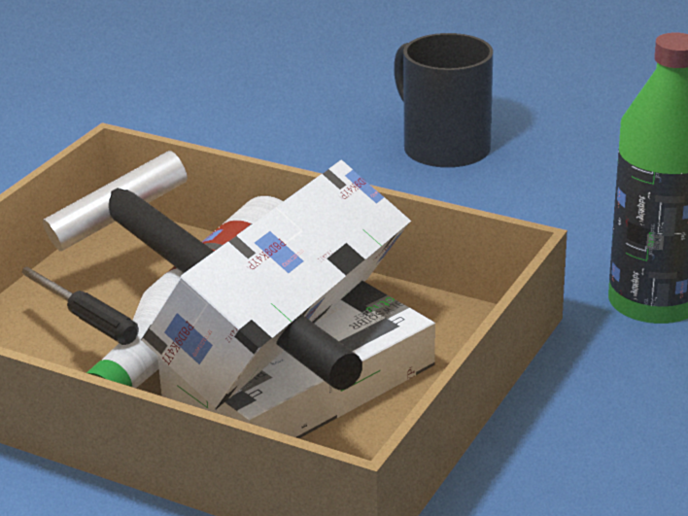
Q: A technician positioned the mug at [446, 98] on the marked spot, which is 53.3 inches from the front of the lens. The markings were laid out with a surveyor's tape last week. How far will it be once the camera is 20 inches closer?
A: 33.3 inches
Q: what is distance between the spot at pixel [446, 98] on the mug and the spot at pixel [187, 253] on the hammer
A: 13.3 inches
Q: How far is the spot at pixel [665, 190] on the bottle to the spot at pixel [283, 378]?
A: 11.7 inches
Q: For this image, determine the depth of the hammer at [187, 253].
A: 43.7 inches
